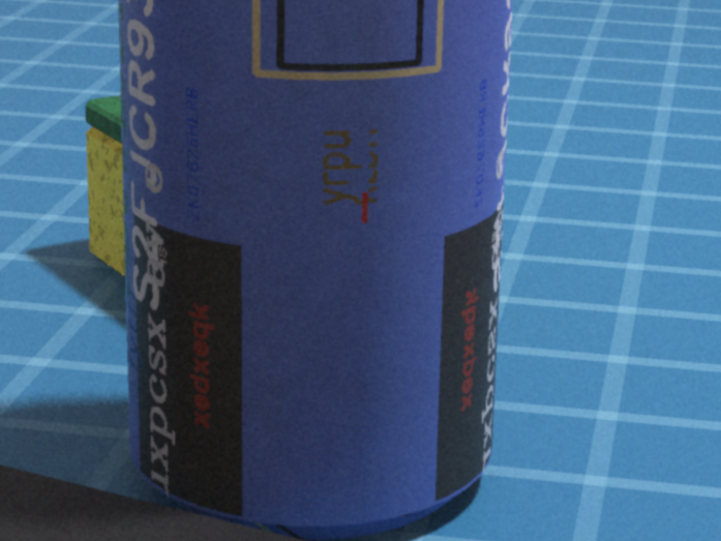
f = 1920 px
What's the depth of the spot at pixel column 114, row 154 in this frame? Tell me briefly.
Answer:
The spot at pixel column 114, row 154 sits about 0.453 m away.
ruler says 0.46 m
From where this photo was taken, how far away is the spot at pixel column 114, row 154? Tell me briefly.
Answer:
0.46 m.
